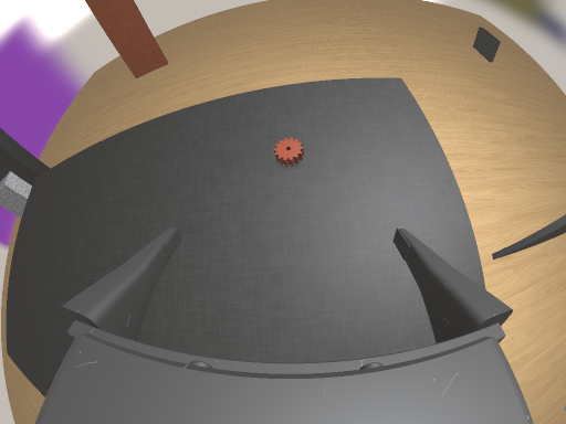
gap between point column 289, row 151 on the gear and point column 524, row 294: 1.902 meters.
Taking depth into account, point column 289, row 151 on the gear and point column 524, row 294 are 1.902 meters apart.
